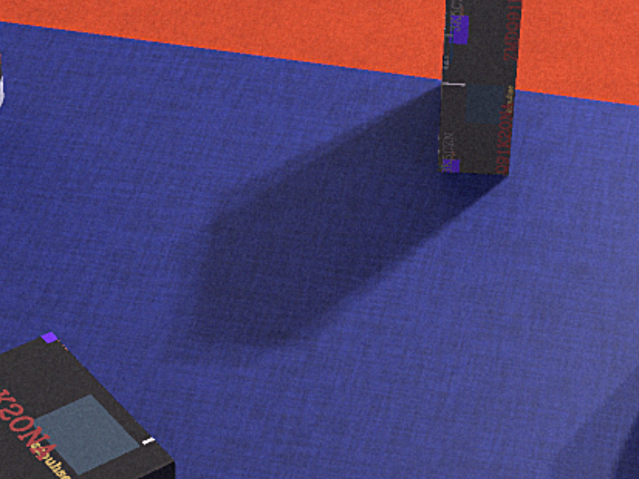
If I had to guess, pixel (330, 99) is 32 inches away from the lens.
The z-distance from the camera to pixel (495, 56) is 52.8 inches.
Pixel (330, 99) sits 56.8 inches from the camera.
